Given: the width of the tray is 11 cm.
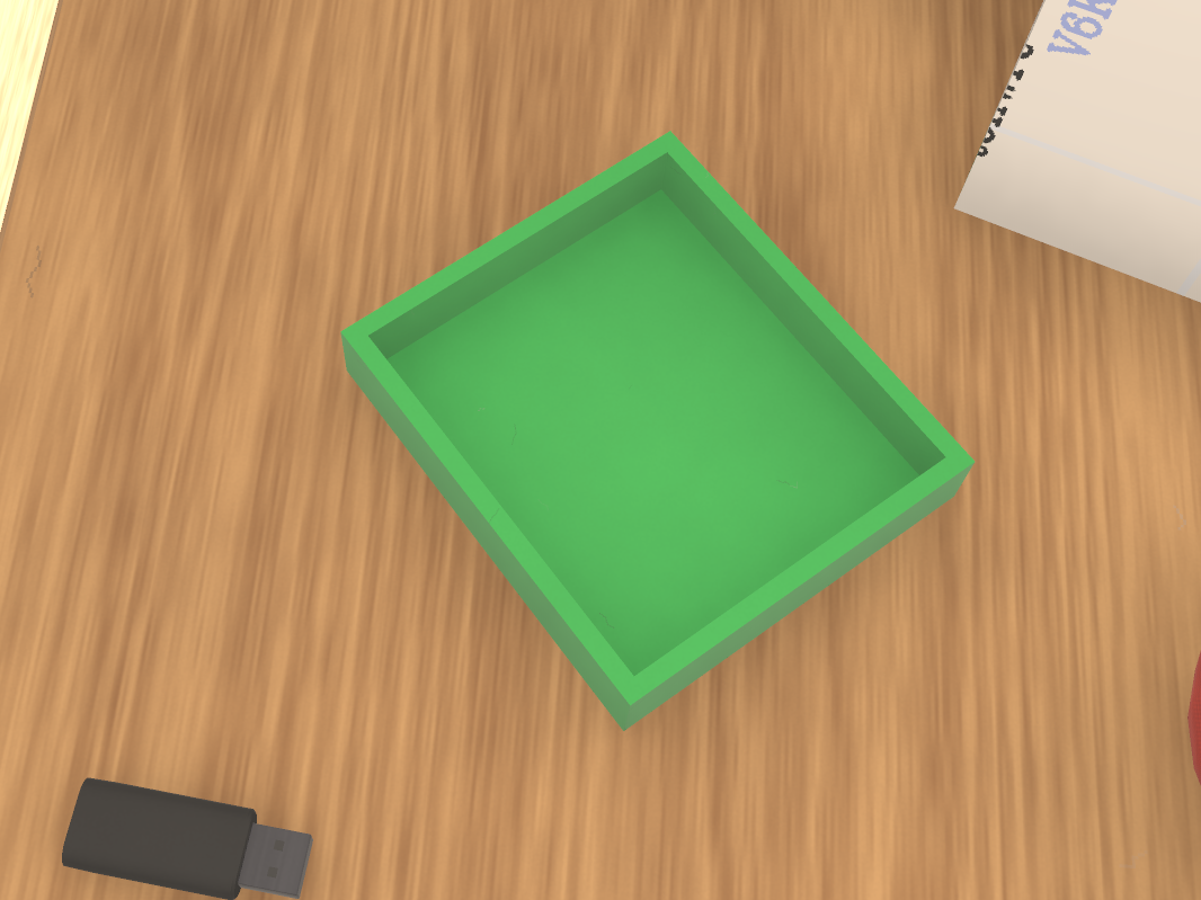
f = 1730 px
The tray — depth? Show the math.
Real size ≈ 11.0 cm (from the question)
Edge pixels: (480, 542), (813, 286)
Apparent size = √((813 − 480)² + (542 − 286)²) = 420 px
Distance from the camera = focal length × real size / apparent size = 1730 × 11.0 / 420 = 45.3 cm
